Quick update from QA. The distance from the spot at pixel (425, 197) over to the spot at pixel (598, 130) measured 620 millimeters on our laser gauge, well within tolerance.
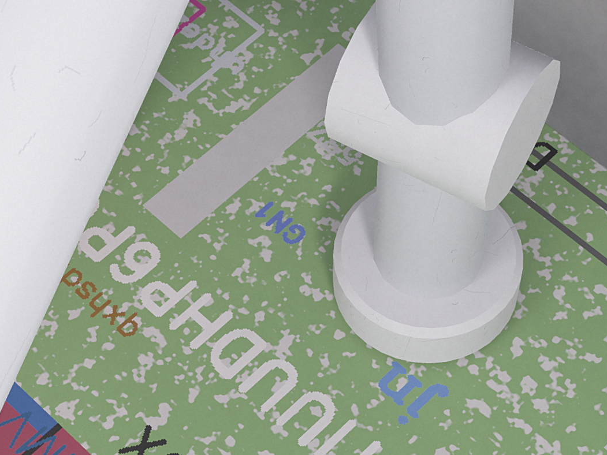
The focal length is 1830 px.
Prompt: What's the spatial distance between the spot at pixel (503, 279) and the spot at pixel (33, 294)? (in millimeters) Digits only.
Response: 432

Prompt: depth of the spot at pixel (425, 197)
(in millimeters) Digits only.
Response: 652

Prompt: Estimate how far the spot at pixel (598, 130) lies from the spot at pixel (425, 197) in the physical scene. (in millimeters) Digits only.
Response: 620

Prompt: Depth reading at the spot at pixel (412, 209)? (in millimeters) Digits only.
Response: 661

